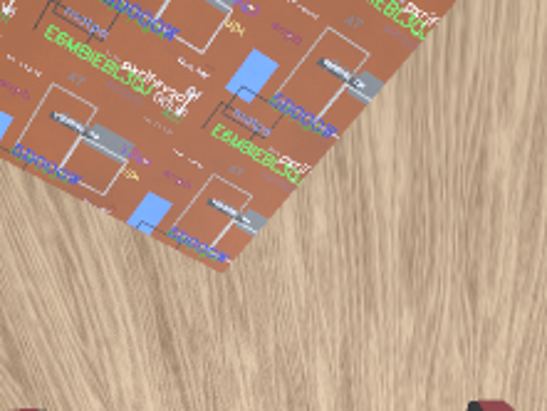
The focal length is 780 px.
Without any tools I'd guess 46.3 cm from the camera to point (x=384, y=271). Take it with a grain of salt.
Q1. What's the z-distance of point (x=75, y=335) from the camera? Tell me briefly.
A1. Somewhere near 38.5 cm.

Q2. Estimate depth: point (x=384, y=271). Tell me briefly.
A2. About 38 cm from the camera.

